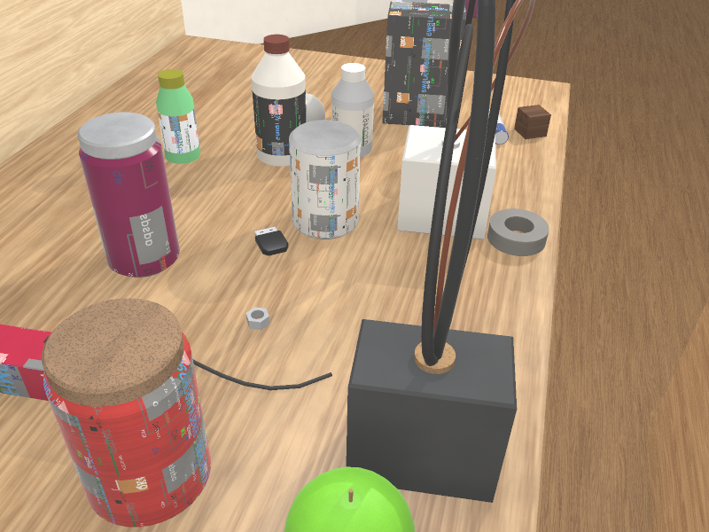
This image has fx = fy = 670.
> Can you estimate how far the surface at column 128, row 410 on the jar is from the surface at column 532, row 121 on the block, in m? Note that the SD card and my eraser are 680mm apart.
About 0.701m
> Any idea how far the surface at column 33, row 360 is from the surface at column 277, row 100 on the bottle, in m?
About 0.417m
